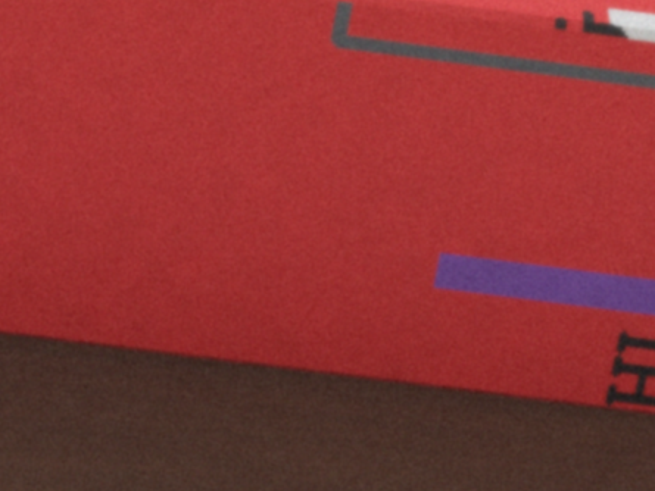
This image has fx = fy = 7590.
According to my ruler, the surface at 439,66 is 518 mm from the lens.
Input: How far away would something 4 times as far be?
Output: Going by the figure you gave, it's 2072 mm.
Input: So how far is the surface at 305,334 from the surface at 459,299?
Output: 11 mm
